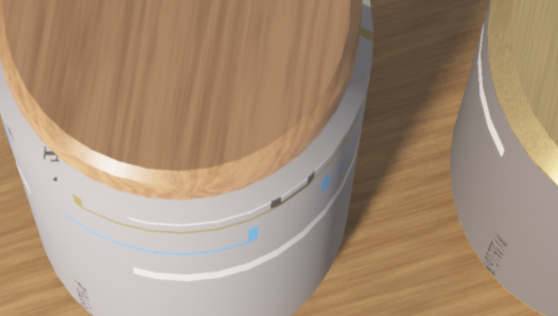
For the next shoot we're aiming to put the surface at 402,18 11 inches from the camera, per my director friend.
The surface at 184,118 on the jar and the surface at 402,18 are 6.7 inches apart.
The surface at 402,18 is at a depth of 25.5 inches.
